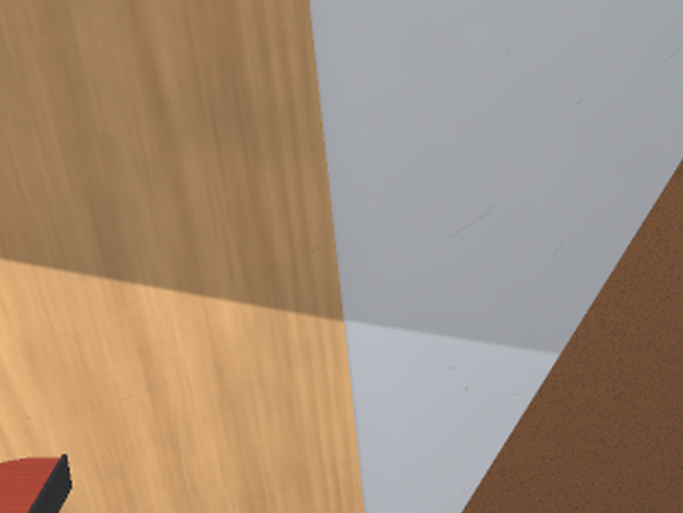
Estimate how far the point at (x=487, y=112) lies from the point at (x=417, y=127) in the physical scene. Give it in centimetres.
3.2
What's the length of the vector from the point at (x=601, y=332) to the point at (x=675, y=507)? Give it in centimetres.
62.2
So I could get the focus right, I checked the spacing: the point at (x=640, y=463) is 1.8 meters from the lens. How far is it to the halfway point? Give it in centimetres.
90
